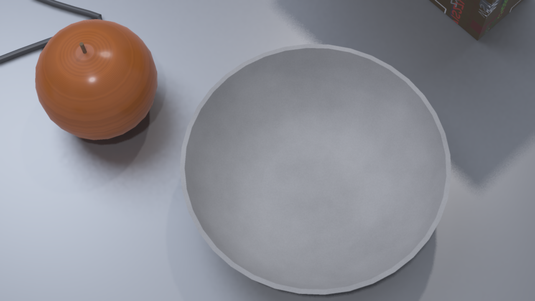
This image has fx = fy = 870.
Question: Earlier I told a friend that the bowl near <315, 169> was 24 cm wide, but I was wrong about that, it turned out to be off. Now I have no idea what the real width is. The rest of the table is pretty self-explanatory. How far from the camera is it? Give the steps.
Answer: True size ~ 16.9 cm
Endpoints: (181, 186), (449, 151)
Apparent size = sqrt((449 - 181)**2 + (186 - 151)**2) = 270 px
Distance = focal length * true size / apparent size = 870 * 16.9 / 270 = 54.5 cm
